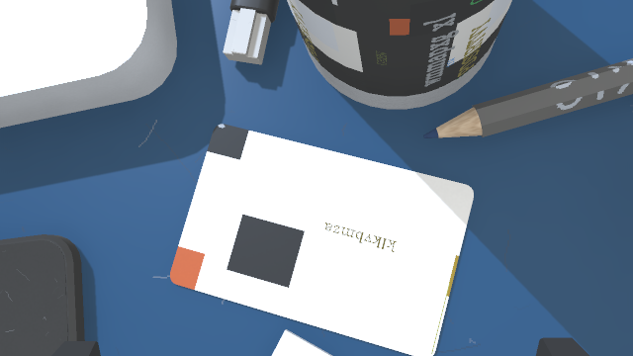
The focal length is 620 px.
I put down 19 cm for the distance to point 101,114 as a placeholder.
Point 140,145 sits 20.6 cm from the camera.
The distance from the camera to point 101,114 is 21 cm.
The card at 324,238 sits 19.2 cm from the camera.
